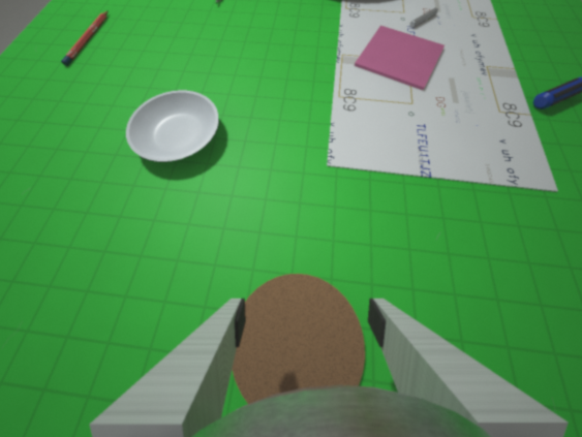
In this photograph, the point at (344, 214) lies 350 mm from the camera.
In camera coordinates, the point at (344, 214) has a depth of 350 mm.
